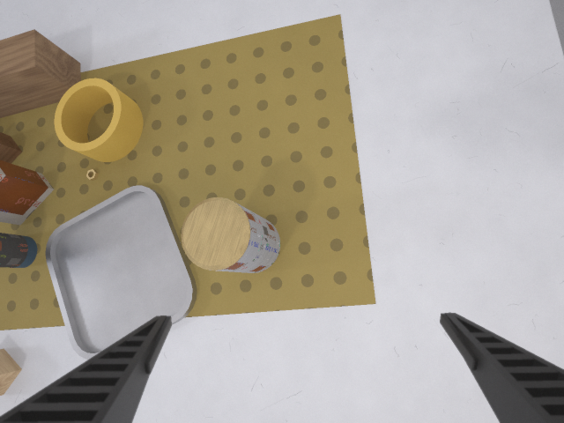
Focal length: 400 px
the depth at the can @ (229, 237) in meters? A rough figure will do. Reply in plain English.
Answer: Along the camera's viewing axis, the can @ (229, 237) is 0.35 metres out.
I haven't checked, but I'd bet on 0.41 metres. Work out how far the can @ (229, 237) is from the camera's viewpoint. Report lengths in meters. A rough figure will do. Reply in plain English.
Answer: Relative to the camera, the can @ (229, 237) sits at a depth of 0.35 metres.
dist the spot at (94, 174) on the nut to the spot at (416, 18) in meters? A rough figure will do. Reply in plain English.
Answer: The 3D distance between the spot at (94, 174) on the nut and the spot at (416, 18) comes to 0.45 metres.
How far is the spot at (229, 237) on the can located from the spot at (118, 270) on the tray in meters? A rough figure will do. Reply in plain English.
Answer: The segment joining the spot at (229, 237) on the can and the spot at (118, 270) on the tray has a length of 0.23 metres.
